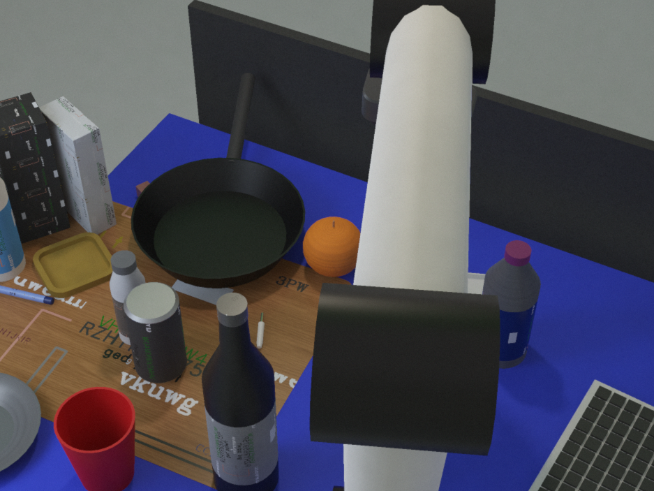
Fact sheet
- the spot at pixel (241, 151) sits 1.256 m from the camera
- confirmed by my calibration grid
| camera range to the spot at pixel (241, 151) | 1.256 m. |
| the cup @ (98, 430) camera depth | 0.99 m. |
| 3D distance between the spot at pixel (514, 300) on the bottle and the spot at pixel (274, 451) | 0.256 m. |
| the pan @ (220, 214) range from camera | 1.224 m. |
